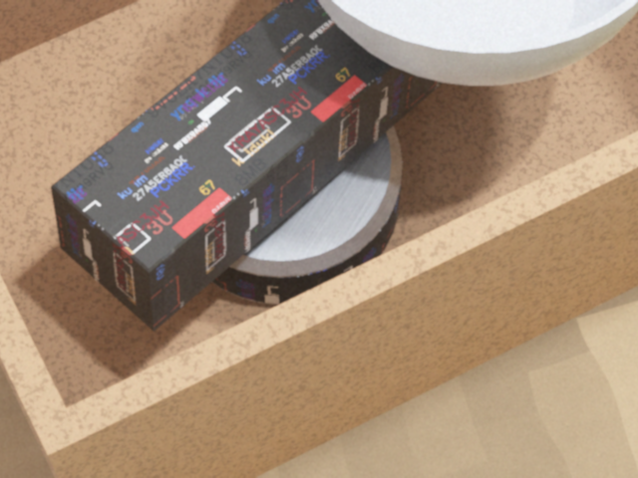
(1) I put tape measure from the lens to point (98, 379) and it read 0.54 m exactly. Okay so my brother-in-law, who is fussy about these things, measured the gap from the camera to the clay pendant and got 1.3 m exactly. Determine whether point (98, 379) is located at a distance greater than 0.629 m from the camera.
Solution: No.
